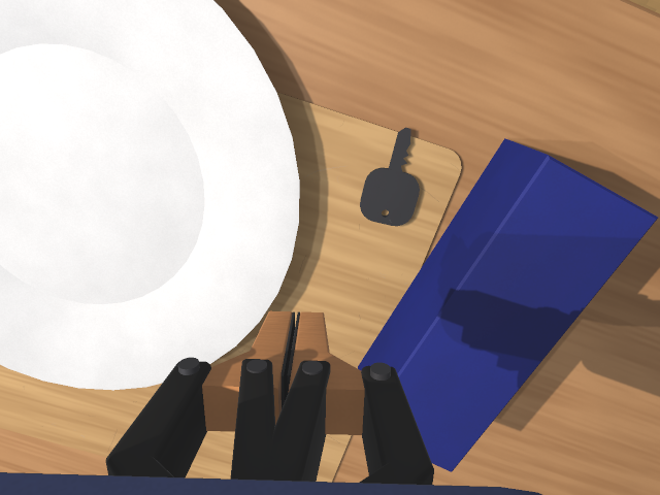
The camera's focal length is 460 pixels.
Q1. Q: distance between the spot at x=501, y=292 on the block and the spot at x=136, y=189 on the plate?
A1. 7.2 inches.

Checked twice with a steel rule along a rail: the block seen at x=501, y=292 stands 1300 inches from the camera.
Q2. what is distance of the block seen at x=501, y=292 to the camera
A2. That 1300 inches doesn't fit this picture. I'd estimate 7.6 inches.

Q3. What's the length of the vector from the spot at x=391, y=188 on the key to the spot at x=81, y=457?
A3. 10.6 inches.

